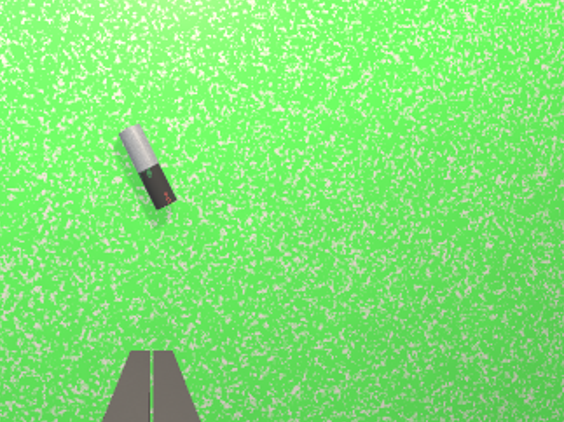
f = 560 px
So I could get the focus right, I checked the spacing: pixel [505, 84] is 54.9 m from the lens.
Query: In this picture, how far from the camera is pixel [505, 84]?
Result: 54.9 m can't be right. It looks like about 54.9 cm.
